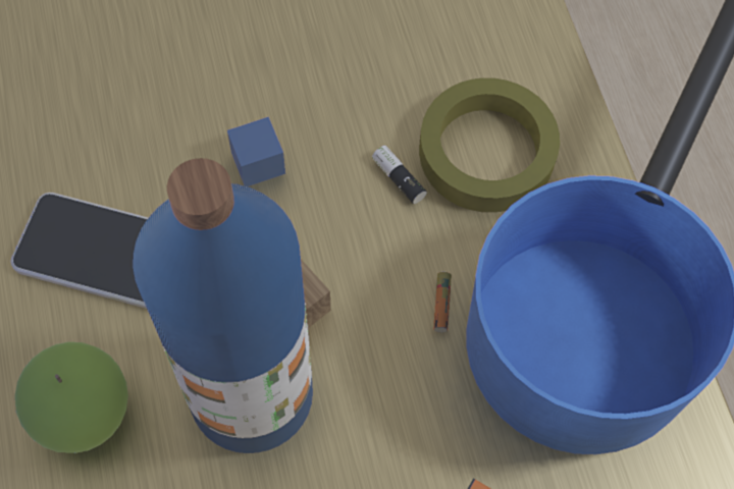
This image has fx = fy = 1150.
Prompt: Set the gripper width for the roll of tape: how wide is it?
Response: Somewhere near 10.4 centimetres.

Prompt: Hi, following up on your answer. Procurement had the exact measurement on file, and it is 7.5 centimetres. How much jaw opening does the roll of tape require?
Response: 7.5 centimetres wide.

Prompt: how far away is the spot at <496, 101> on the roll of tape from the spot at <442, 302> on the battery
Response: Straight line: 12.6 centimetres.

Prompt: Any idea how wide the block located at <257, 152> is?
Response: 2.7 centimetres wide.

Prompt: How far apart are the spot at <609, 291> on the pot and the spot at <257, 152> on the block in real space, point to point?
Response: 20.2 centimetres

